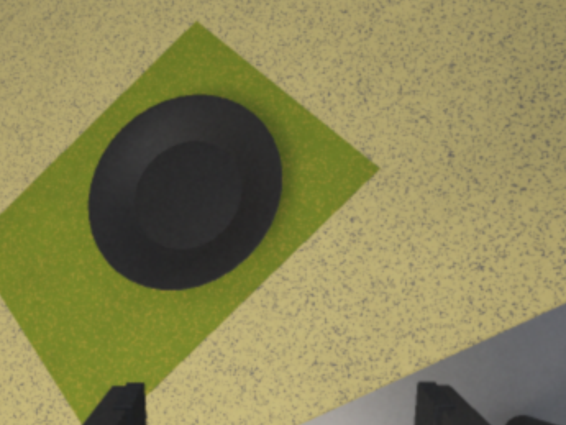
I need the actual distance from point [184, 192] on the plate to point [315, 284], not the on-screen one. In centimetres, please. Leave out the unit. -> 17.1
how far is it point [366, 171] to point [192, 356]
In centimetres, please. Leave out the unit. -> 24.7
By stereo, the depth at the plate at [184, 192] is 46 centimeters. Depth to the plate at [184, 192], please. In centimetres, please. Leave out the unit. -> 46
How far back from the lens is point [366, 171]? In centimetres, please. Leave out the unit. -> 43.4
